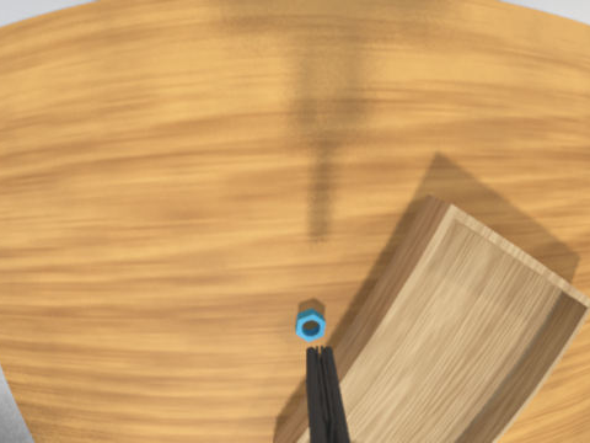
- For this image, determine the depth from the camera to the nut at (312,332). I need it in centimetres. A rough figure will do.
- 18 centimeters
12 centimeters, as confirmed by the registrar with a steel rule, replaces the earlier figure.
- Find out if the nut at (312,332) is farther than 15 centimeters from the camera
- no
